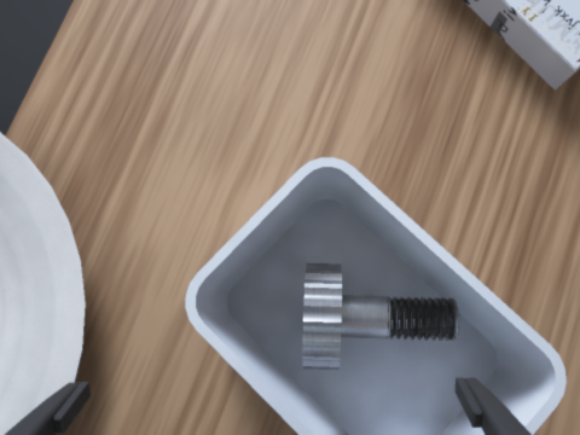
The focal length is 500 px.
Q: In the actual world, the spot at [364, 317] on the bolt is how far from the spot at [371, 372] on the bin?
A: 4.4 centimeters.
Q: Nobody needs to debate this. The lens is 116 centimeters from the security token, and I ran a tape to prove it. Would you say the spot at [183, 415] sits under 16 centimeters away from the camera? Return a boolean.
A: False
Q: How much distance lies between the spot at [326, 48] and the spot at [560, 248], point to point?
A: 16.7 centimeters.
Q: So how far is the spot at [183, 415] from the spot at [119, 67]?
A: 19.3 centimeters.
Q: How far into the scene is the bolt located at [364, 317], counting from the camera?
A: 22 centimeters.
